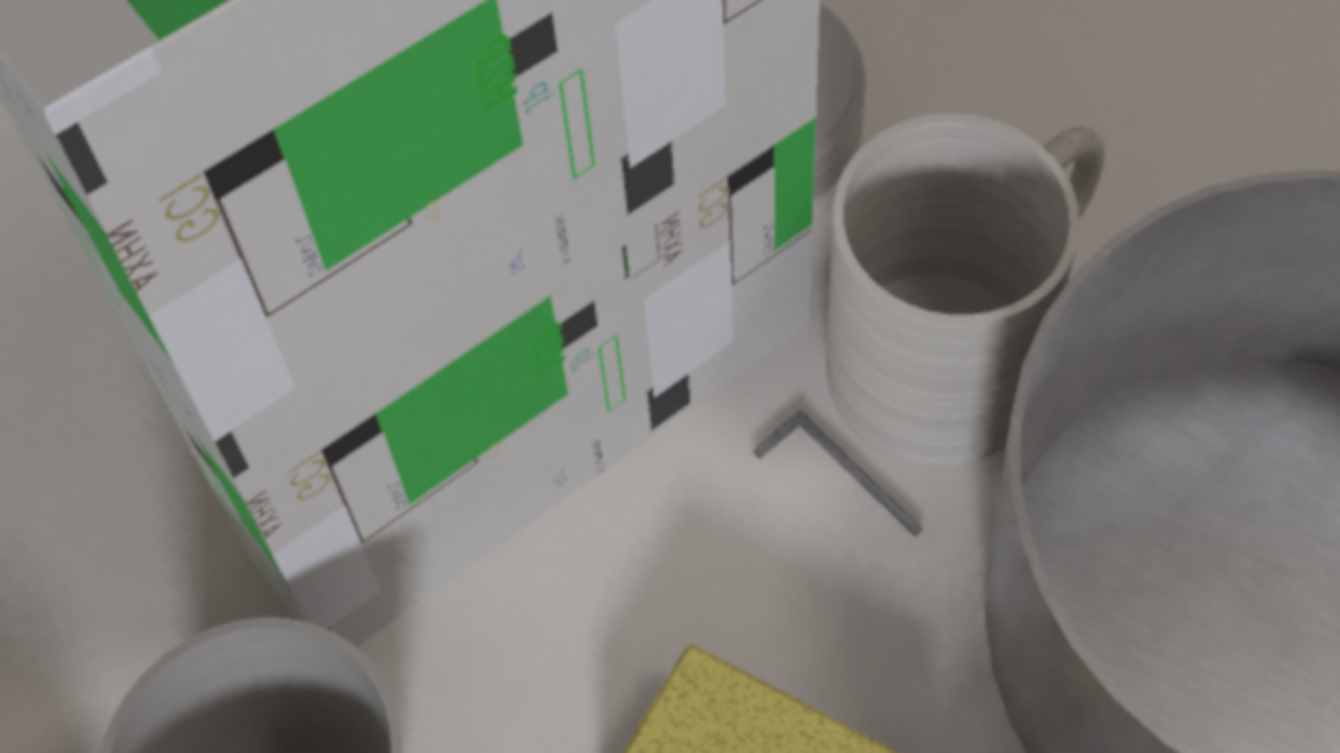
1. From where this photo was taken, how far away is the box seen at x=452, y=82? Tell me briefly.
Maybe 49.8 cm.
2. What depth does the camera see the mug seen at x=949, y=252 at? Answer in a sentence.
It's about 74.2 cm away.
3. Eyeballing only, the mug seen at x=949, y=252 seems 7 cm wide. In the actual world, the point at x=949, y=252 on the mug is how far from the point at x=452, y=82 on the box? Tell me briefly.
Around 28 cm.
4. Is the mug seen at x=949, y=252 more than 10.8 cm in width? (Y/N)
N.
